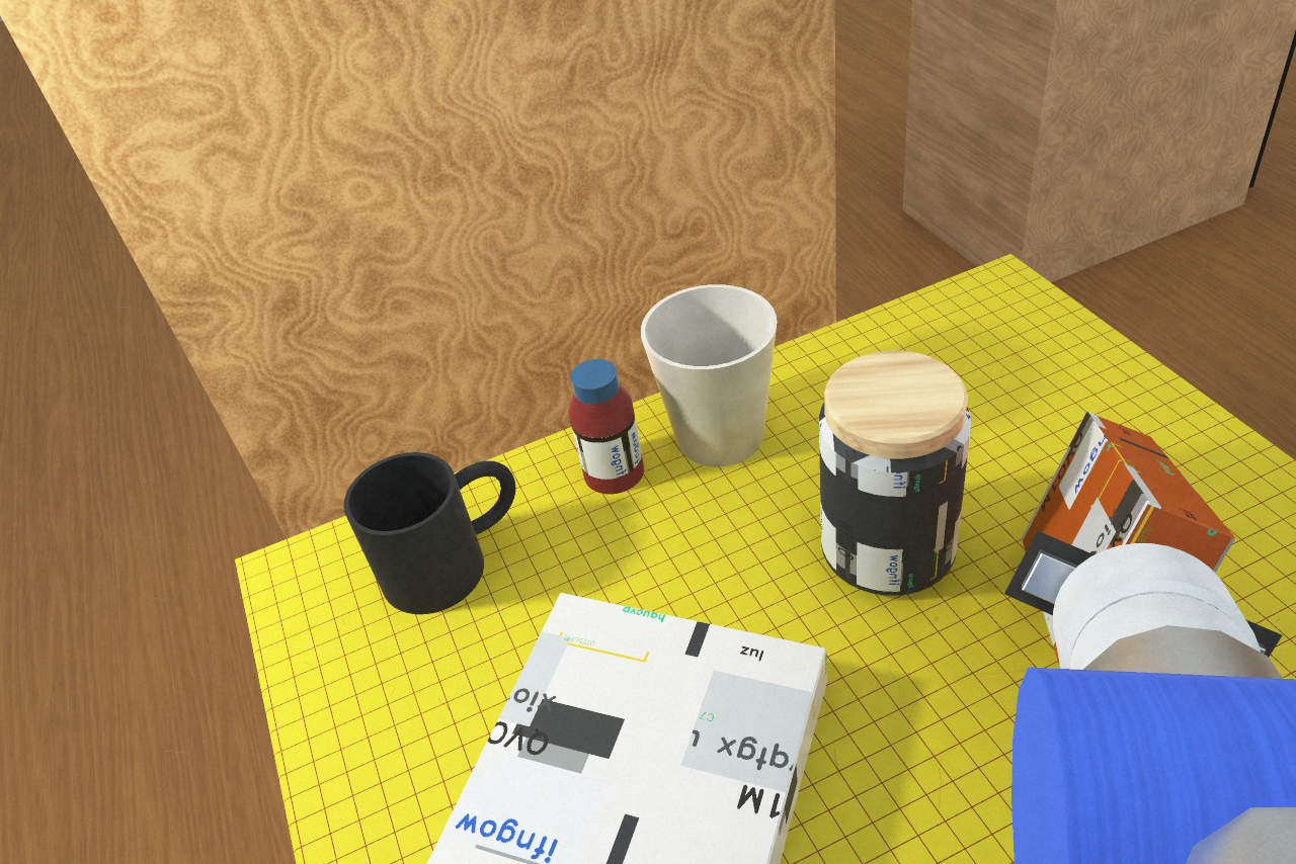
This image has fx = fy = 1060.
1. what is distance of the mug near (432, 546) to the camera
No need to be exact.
About 64cm.
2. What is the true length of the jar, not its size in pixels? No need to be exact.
Looks like 15cm.
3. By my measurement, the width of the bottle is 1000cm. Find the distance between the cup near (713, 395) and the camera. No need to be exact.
Roughly 68cm.
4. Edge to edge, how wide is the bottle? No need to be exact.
1000cm can't be right. It looks like about 4cm.
